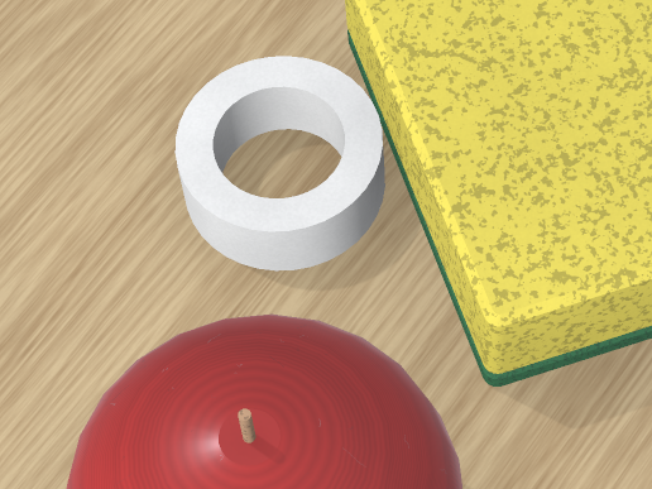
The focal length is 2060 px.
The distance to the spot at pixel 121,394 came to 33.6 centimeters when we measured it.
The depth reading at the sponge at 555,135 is 38.6 centimeters.
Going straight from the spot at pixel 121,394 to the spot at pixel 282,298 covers 7.3 centimeters.
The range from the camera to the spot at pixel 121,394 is 33.6 centimeters.
